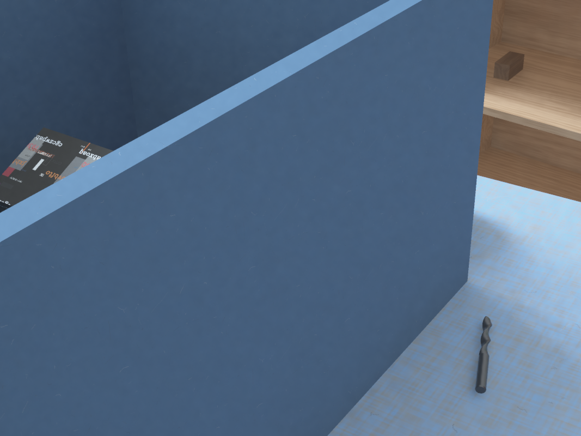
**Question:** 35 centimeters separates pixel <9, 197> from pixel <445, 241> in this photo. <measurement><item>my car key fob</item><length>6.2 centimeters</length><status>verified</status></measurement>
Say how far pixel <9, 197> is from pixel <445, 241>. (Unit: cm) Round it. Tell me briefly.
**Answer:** That's given as 35 centimeters.

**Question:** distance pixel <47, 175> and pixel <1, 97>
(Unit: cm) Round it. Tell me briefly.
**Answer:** It comes to 11 centimeters.

